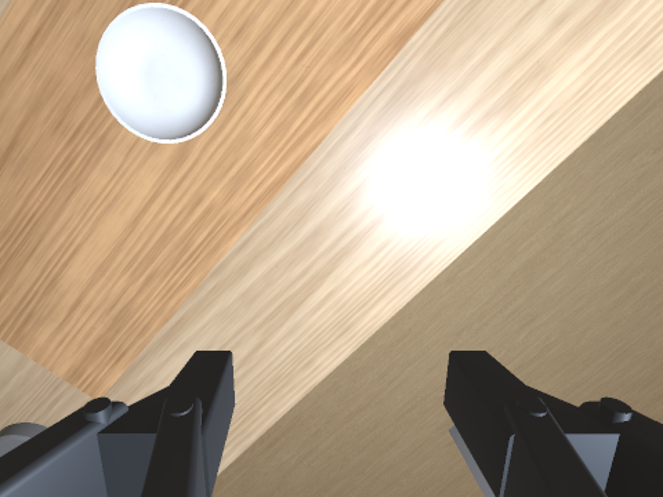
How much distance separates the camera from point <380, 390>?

46 inches

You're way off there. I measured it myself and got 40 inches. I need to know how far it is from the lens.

40 inches

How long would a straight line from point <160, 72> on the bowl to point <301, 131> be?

4 inches

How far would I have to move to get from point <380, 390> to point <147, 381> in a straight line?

31 inches

